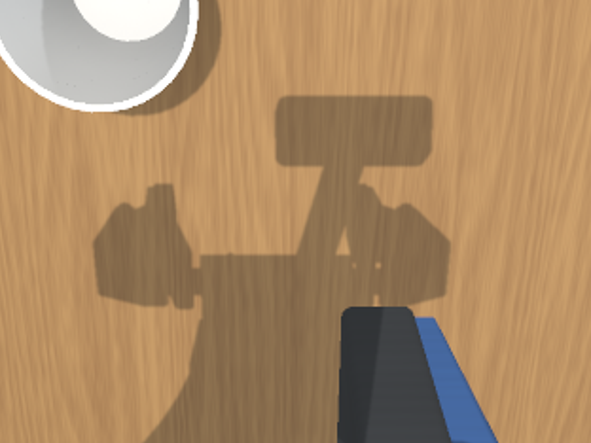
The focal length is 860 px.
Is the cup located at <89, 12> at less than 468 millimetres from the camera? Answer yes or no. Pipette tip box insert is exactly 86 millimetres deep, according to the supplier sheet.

yes

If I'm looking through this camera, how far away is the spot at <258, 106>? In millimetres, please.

421 millimetres

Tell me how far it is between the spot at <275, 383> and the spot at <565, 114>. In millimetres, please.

210 millimetres

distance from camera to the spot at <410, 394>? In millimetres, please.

77 millimetres

